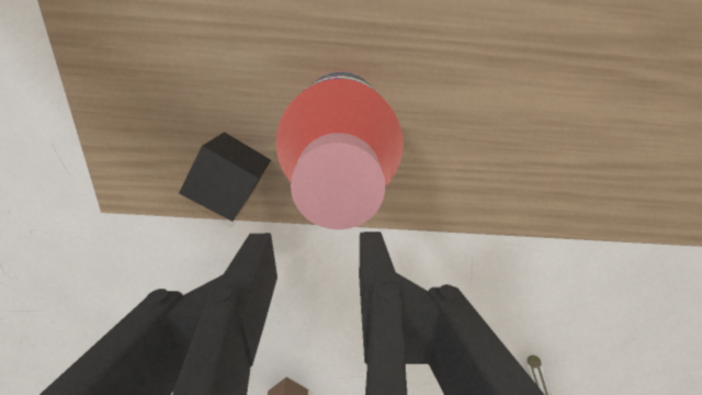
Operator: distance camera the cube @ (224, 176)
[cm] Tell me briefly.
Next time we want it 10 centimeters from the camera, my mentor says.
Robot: The cube @ (224, 176) sits about 21.4 centimeters away.
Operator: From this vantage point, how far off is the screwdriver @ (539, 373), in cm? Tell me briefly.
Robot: 35.5 centimeters or so.
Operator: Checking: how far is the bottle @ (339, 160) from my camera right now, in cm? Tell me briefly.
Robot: Estimated at 9.3 centimeters.
